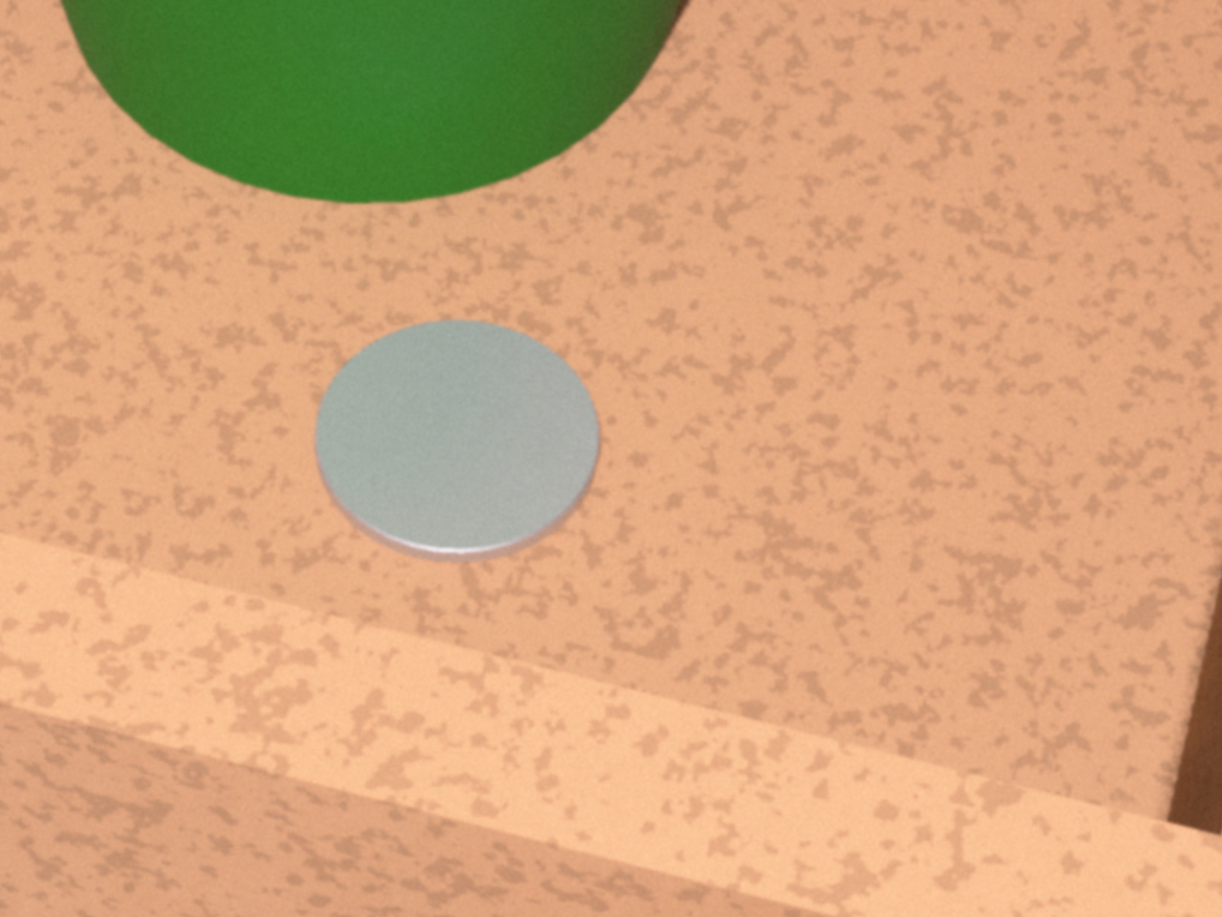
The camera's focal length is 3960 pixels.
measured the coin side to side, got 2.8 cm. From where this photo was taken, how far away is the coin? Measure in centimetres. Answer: The depth is 38.9 cm.
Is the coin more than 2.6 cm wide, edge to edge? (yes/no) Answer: Yes
